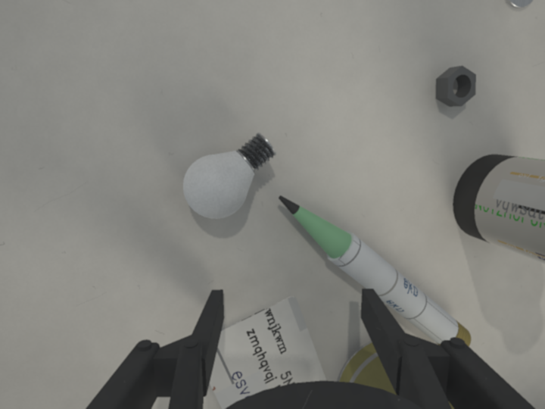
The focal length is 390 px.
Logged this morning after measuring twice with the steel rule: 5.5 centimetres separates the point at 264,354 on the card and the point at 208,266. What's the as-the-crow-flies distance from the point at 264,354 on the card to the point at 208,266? 5.5 centimetres
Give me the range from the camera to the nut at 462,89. 18.8 centimetres
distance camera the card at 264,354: 19.1 centimetres
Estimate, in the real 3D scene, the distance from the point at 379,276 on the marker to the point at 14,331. 15.7 centimetres
